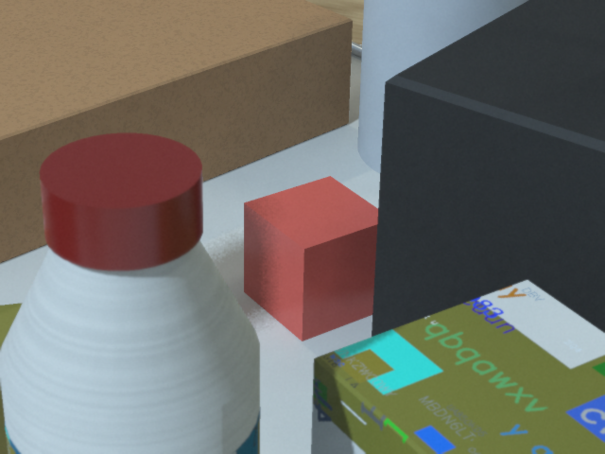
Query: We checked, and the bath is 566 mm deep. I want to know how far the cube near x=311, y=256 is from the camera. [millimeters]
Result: 432 mm
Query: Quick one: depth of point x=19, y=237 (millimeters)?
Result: 484 mm
